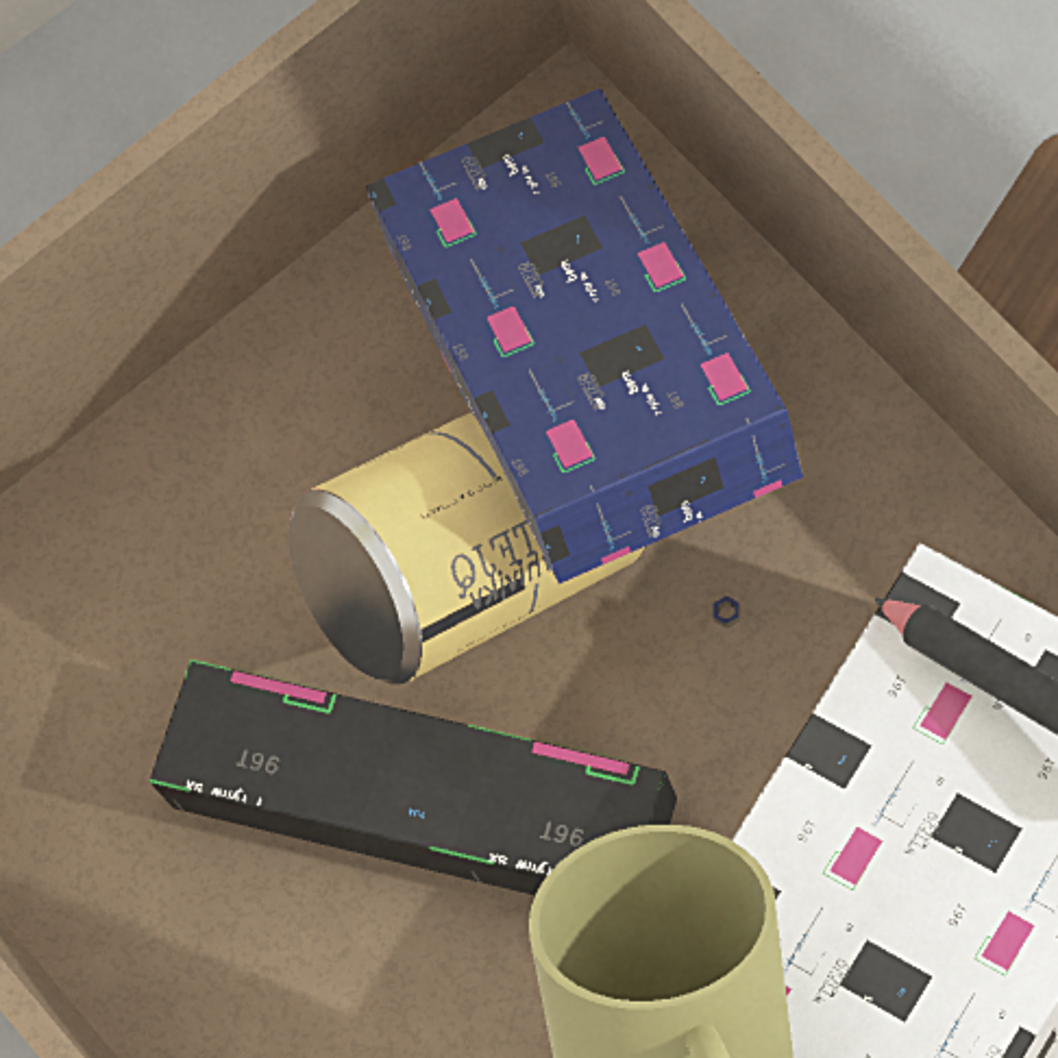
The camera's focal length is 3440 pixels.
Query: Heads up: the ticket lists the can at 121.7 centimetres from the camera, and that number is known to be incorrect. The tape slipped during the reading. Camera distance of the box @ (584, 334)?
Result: The box @ (584, 334) has a depth from the camera of 118.4 centimetres.
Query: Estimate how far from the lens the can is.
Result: The camera is separated from the can by 116.7 centimetres.
